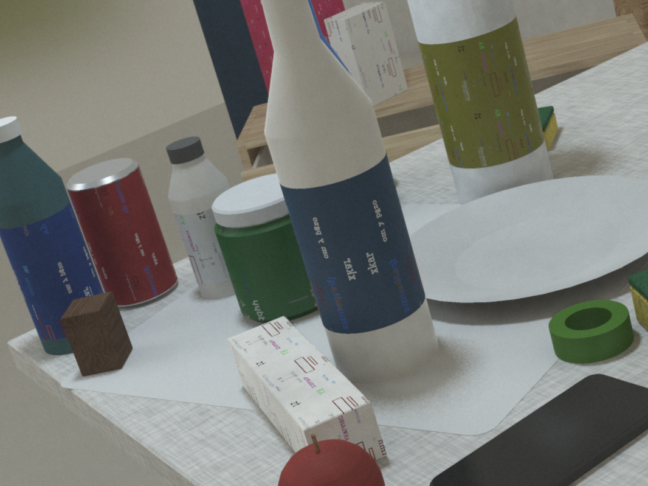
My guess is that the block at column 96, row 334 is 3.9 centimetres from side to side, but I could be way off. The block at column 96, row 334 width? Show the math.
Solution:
Distance from the camera ≈ 109.8 cm
Endpoints: (70, 344), (124, 324)
Size in pixels = √((124 − 70)² + (344 − 324)²) = 58 px
Focal length ≈ 1360 px
Real size = distance from the camera × size in pixels ÷ focal length = 109.8 × 58 ÷ 1360 = 4.7 cm
